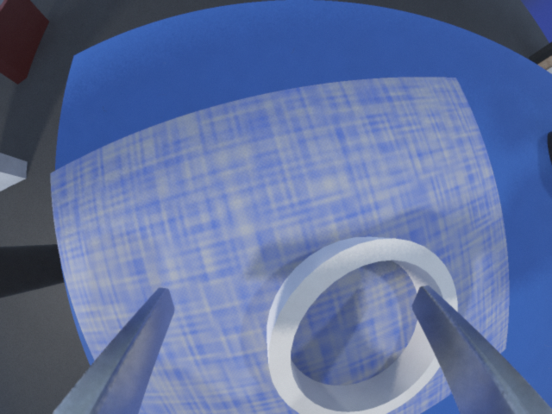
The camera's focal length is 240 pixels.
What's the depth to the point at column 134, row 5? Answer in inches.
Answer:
31.9 in
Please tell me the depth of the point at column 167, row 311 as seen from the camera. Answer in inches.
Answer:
3.1 in
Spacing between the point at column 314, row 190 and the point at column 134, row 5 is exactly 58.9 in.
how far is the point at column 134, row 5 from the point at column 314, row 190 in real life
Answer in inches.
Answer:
58.9 in
